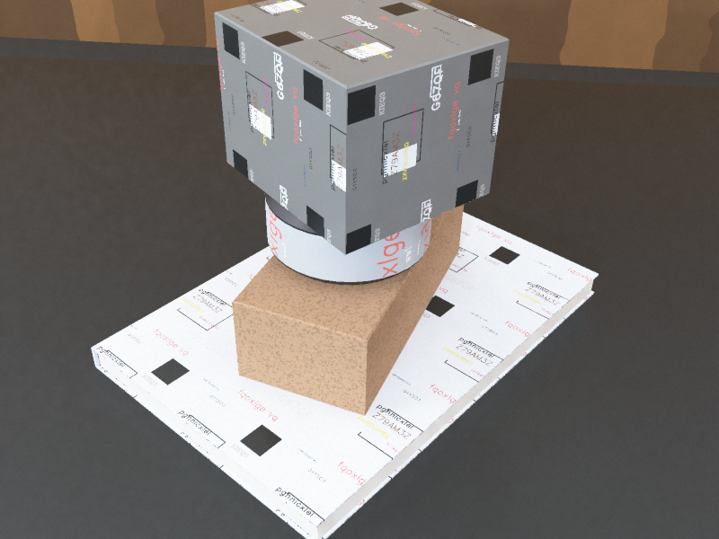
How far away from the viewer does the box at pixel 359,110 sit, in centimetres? 32.6 cm
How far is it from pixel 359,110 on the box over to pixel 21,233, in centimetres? 32 cm
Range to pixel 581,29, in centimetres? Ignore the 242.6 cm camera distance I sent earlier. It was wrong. 248.1 cm
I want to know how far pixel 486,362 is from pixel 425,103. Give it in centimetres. 15.2 cm
